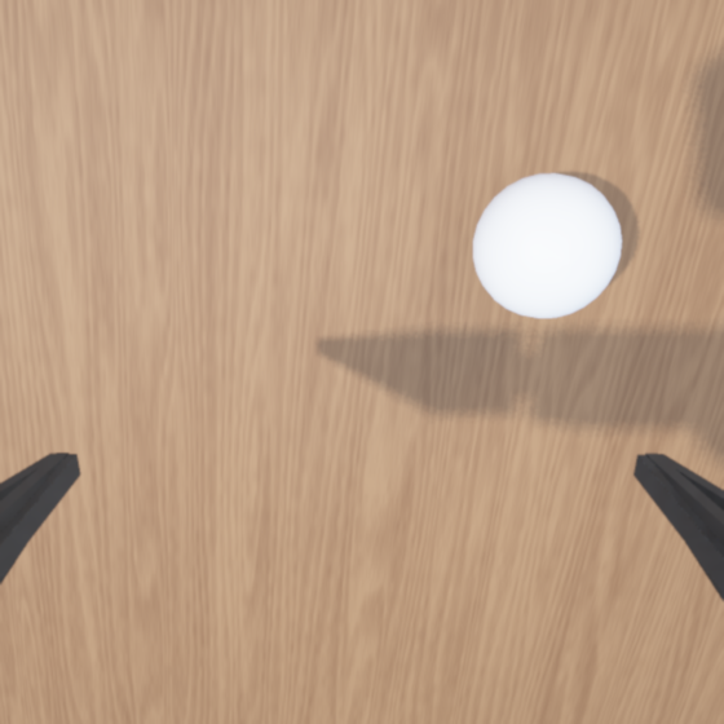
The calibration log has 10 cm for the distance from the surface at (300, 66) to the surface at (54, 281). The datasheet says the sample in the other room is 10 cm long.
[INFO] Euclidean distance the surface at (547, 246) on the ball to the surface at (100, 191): 13 cm
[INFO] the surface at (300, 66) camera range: 18 cm
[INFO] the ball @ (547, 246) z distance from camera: 15 cm
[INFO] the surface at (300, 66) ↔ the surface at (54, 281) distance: 10 cm
